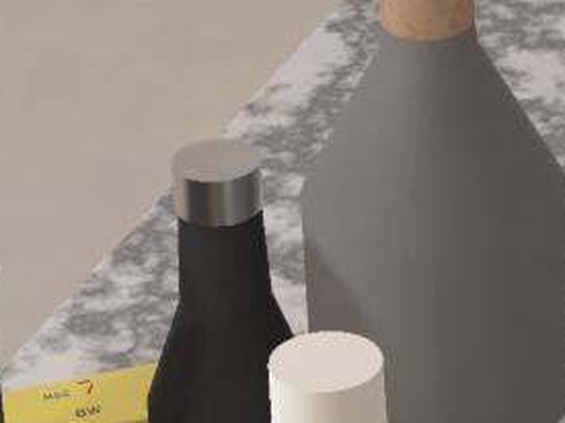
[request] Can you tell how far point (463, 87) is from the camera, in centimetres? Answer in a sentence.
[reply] In camera coordinates, point (463, 87) has a depth of 115.6cm.
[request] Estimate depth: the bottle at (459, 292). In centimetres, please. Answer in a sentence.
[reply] Along the camera's viewing axis, the bottle at (459, 292) is 116.2cm out.
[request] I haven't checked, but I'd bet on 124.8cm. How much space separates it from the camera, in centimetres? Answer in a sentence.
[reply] The camera sees the bottle at (459, 292) at a depth of 116.2cm.
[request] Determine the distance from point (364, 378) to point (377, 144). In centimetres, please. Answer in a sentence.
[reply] Measured in 3D, the distance from point (364, 378) to point (377, 144) is 22.3cm.
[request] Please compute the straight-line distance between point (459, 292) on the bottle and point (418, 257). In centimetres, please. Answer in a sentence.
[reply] A string stretched from point (459, 292) on the bottle to point (418, 257) would measure 1.8cm.
